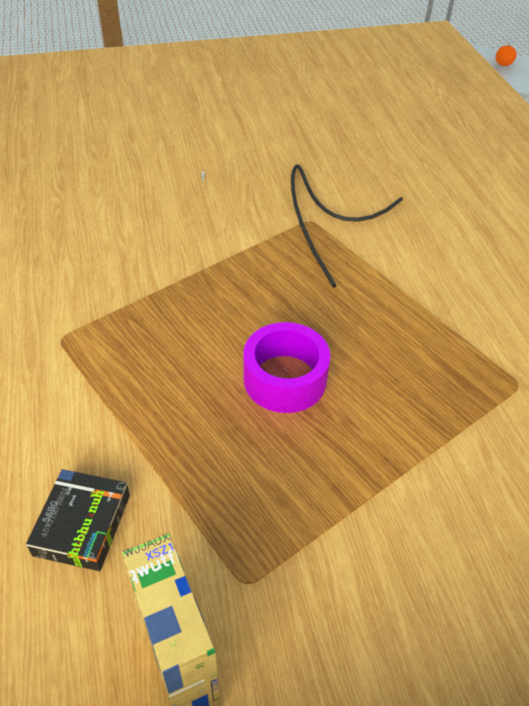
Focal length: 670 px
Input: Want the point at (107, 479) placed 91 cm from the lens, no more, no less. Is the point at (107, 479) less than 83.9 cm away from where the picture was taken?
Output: Yep.
